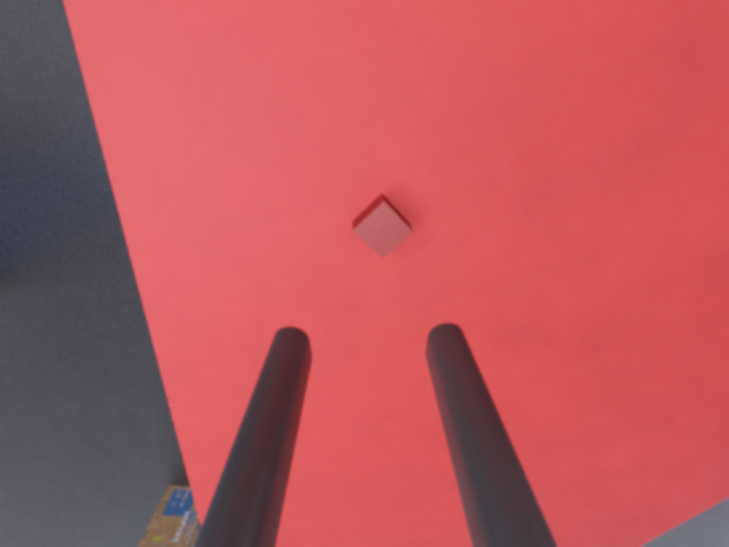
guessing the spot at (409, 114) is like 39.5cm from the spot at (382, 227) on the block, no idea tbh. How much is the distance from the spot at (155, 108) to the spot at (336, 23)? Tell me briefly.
About 10.5cm, straight-line.

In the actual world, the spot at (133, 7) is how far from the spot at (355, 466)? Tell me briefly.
I'd say 43.1cm.

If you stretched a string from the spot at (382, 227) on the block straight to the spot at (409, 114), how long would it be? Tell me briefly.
My estimate is 6.3cm.

